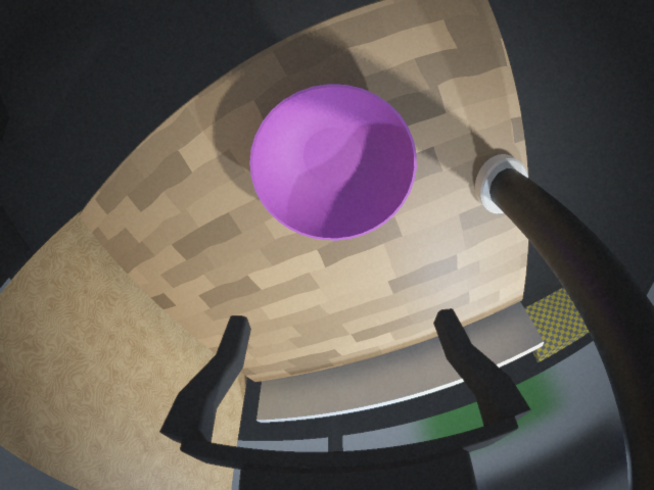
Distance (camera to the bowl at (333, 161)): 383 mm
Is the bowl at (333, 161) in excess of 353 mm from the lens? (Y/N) Y.
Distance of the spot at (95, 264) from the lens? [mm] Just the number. 479
